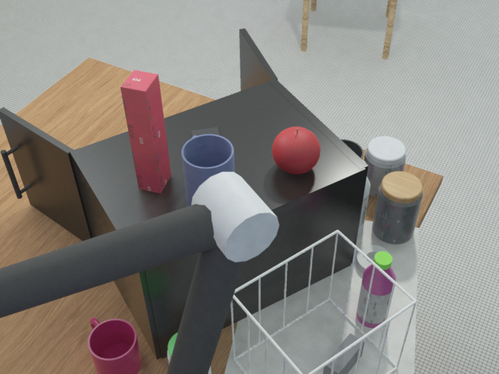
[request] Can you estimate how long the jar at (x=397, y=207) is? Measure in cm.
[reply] close to 15 centimeters
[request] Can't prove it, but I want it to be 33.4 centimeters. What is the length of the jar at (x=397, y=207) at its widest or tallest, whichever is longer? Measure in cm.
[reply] My estimate is 15 centimeters.
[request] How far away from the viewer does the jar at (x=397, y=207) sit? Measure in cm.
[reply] That's 126.8 centimeters.
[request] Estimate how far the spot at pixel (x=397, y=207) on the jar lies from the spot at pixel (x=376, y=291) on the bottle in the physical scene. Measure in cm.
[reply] It comes to 20.8 centimeters.
